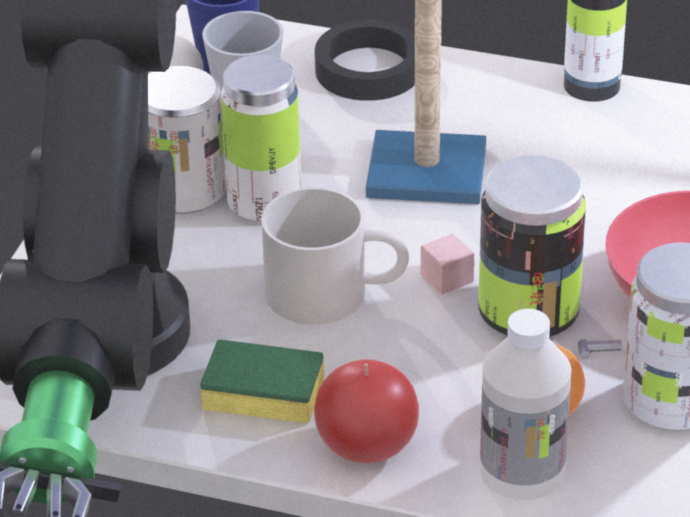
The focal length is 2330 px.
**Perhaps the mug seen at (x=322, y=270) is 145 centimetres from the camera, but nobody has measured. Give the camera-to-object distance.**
188 centimetres.

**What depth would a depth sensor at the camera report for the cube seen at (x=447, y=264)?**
192 centimetres.

